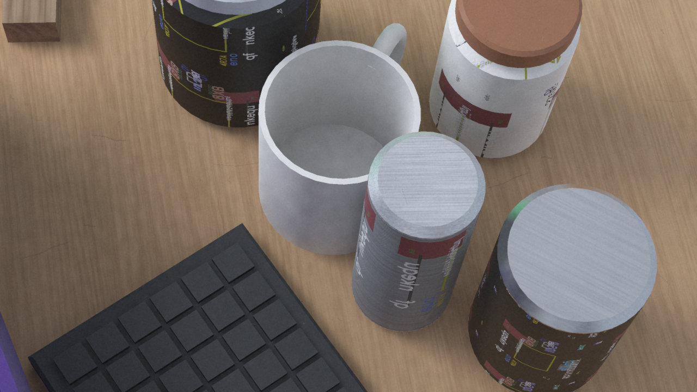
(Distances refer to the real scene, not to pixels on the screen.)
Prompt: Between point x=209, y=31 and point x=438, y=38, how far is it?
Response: Around 17.5 cm.

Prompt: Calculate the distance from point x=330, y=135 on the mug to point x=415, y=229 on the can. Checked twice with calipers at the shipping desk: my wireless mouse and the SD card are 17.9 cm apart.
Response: Around 17.2 cm.

